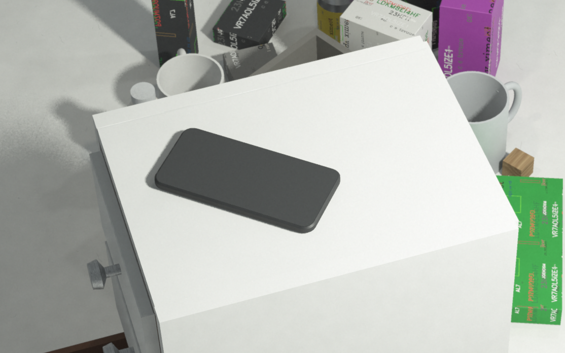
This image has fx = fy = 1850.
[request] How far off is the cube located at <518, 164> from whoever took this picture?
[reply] 2.3 metres
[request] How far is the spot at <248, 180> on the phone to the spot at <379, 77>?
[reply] 0.18 metres
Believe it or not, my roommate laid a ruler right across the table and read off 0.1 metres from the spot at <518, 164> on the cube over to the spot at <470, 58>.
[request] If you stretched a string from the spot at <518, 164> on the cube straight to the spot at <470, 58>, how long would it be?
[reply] 0.1 metres
